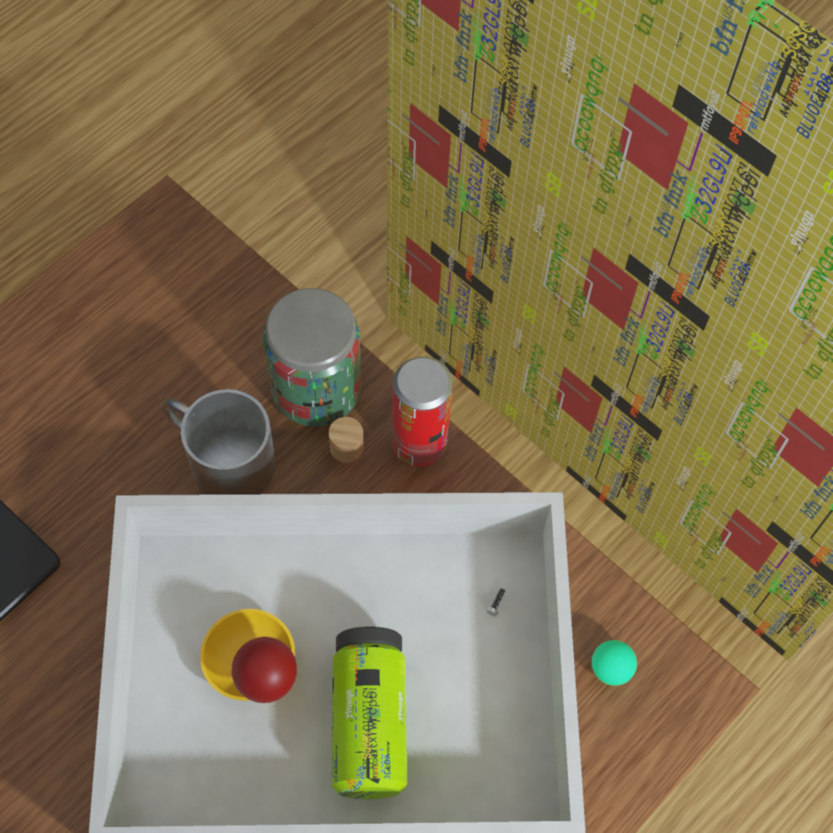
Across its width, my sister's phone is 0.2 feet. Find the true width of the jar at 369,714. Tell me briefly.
About 0.2 feet.
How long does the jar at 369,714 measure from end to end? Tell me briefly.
close to 0.5 feet
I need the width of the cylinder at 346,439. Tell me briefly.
The cylinder at 346,439: about 0.1 feet.
